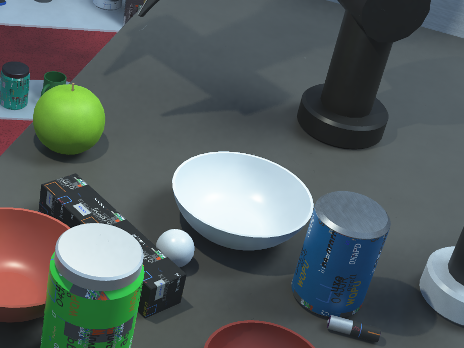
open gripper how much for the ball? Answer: About 1.5 inches.
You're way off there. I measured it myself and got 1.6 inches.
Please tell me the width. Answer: 1.6 inches, going by the figure you gave.
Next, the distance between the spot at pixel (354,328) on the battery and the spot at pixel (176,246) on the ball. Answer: I get 8.2 inches.
